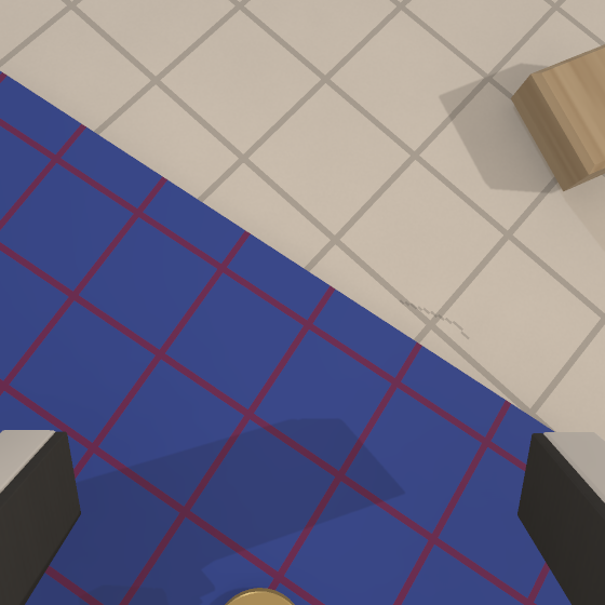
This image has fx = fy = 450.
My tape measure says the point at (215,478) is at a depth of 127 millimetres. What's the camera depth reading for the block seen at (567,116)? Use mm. Around 138 millimetres
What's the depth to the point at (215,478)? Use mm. 127 millimetres
